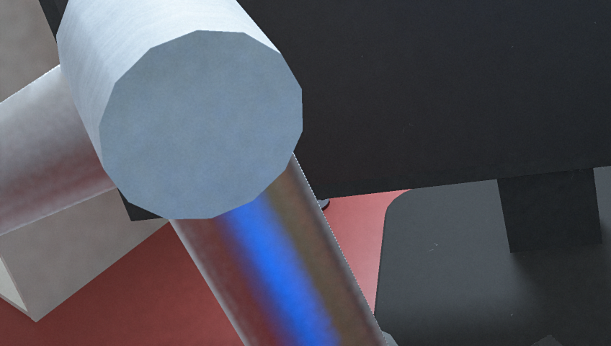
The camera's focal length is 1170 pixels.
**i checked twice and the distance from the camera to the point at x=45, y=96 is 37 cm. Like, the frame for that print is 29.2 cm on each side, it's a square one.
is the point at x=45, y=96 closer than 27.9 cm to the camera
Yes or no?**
no

